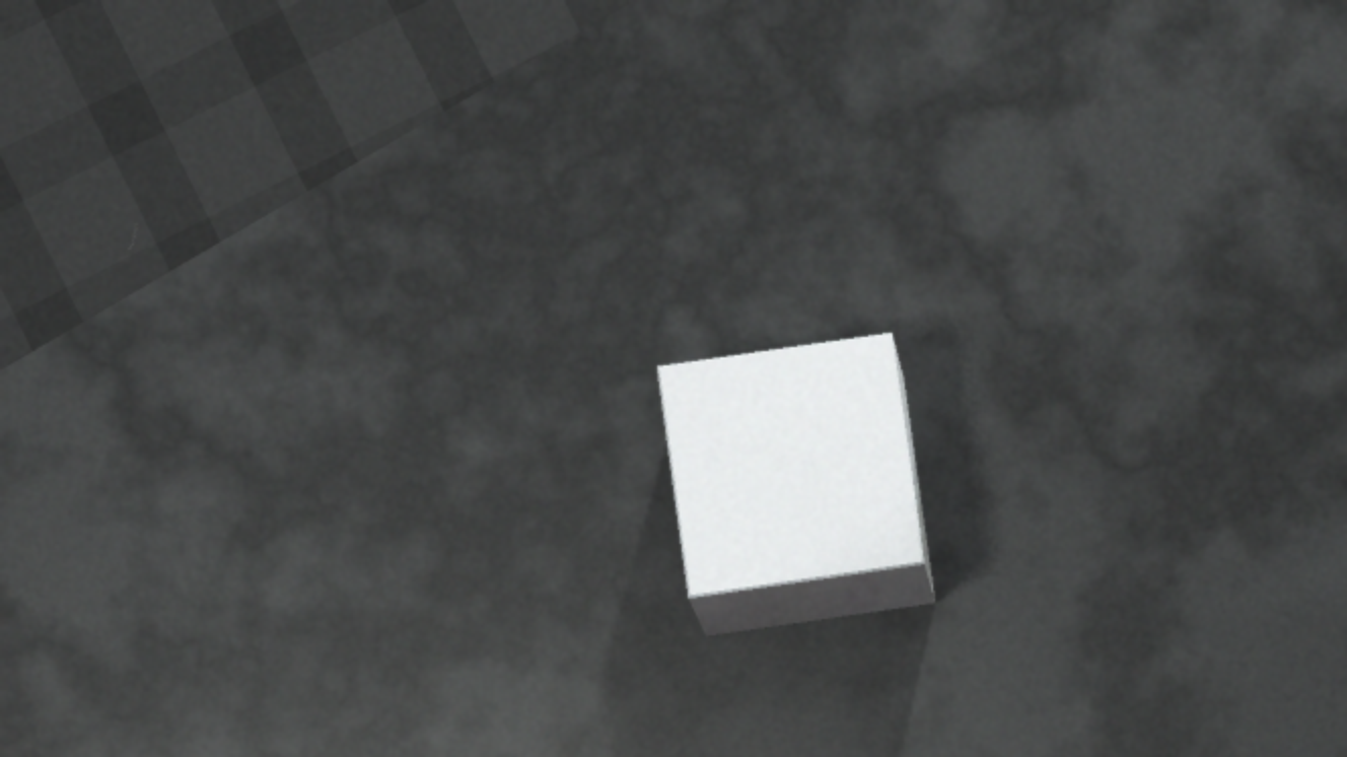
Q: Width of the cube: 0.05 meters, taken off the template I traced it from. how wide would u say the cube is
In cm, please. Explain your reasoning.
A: Real size = 5.0 cm (from the question)
Answer: 5.0 cm
